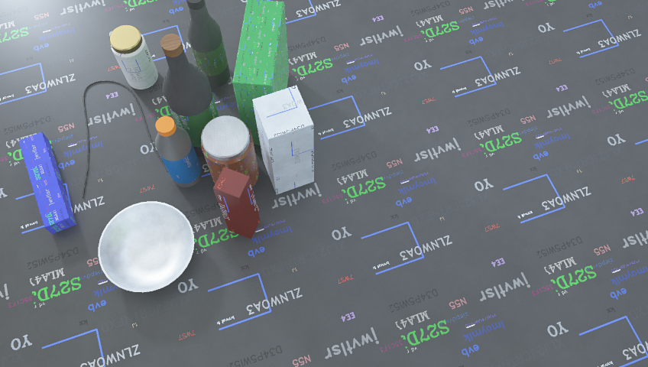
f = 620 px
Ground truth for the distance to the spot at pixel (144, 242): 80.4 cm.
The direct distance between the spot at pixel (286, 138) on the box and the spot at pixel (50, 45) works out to 45.8 cm.
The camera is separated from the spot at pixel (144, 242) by 80.4 cm.
